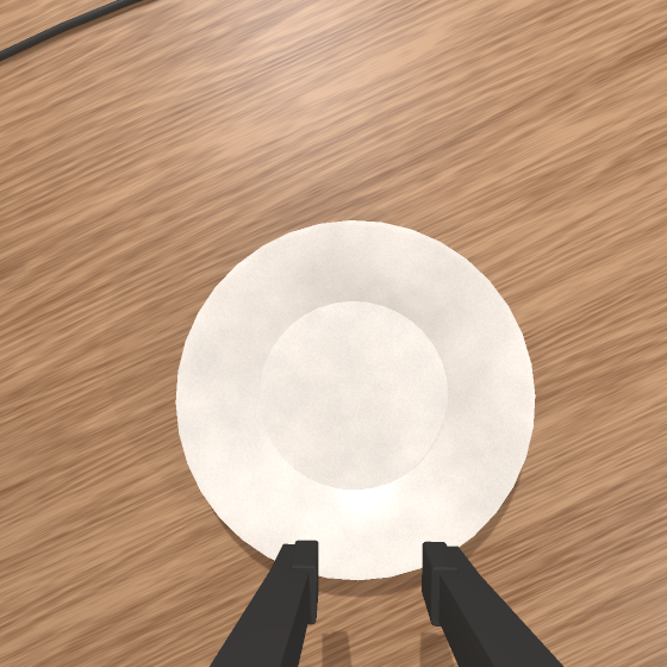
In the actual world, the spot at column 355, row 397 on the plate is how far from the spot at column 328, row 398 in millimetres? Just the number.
13
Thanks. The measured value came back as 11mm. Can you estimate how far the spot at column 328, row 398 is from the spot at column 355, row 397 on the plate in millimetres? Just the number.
11
